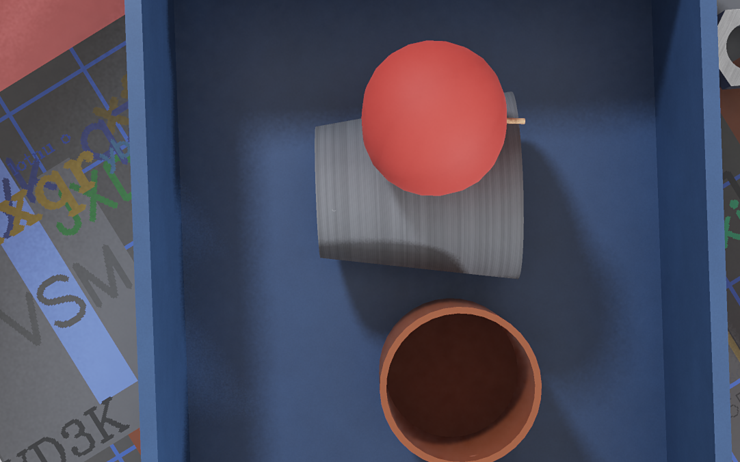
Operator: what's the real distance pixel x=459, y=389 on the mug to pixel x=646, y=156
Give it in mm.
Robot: roughly 153 mm
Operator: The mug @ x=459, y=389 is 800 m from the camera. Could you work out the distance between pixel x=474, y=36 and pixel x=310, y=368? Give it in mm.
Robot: roughly 190 mm
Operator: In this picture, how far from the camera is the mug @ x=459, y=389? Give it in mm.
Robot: Roughly 803 mm. The 800 m figure must have the wrong number or unit.
